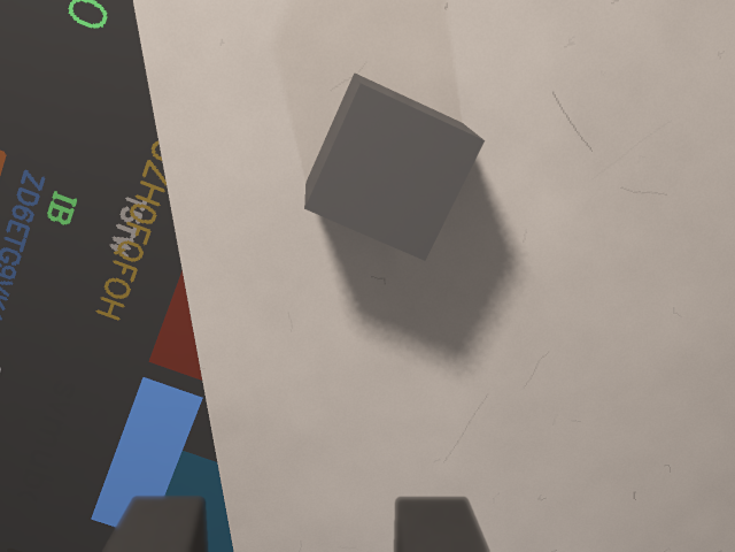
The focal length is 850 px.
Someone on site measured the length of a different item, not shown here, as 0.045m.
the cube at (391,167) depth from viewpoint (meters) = 0.27
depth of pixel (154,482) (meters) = 0.348
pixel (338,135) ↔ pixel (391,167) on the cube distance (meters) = 0.02
